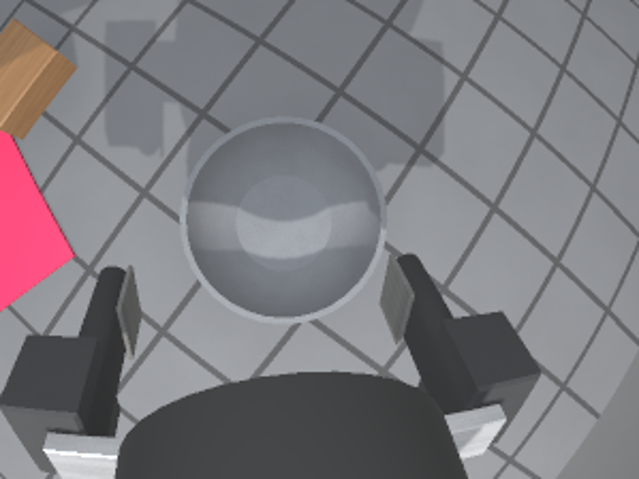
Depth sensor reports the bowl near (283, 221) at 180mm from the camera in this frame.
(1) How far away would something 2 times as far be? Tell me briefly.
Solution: Going by the figure you gave, it's 360mm.
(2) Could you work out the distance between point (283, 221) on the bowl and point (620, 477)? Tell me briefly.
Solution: The straight-line distance between point (283, 221) on the bowl and point (620, 477) is 987mm.
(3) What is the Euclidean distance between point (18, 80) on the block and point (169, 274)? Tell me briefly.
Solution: Taking depth into account, point (18, 80) on the block and point (169, 274) are 110mm apart.
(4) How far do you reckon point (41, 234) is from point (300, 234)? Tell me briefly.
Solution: In the real scene, point (41, 234) and point (300, 234) are separated by 115mm, point to point.
